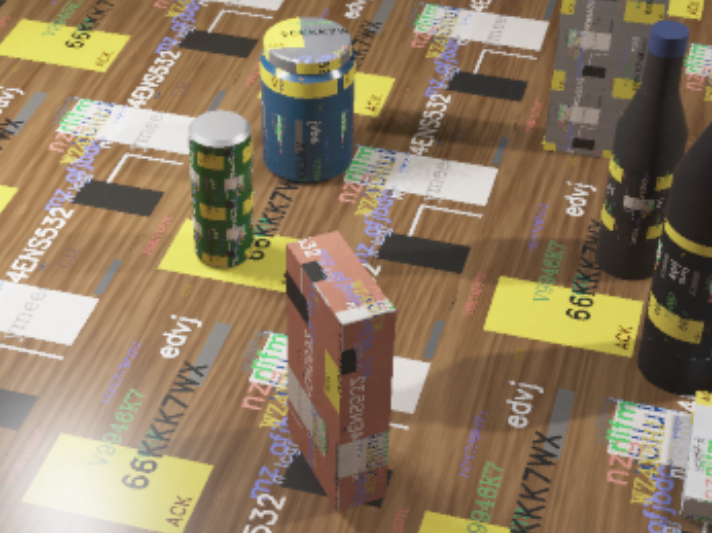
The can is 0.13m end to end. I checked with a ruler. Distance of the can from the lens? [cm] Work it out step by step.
Actual span = 13.0 cm (given)
Opposite edges: (218, 111), (225, 265)
Span in pixels = sqrt((225 - 218)^2 + (265 - 111)^2) = 154 px
Focal length: about 1550 px
Depth = focal length * actual span / span in pixels = 1550 * 13.0 / 154 = 130.8 cm
